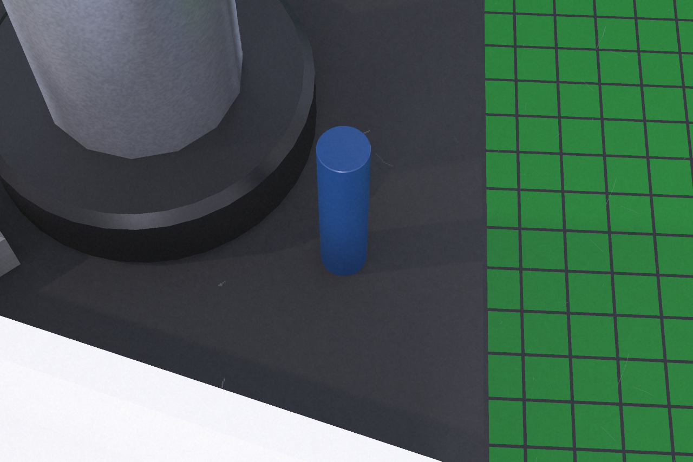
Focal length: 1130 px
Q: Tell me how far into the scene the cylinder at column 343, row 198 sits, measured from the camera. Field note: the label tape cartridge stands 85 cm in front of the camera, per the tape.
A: around 36.6 cm
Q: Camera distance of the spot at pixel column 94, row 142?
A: around 39.8 cm
